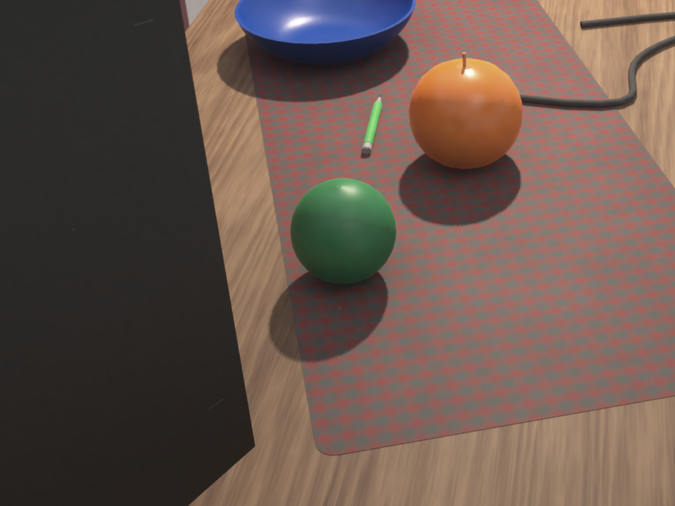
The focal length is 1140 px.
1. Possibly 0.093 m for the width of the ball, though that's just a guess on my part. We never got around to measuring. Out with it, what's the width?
0.065 m
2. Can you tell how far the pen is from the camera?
0.886 m
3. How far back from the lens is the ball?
0.688 m
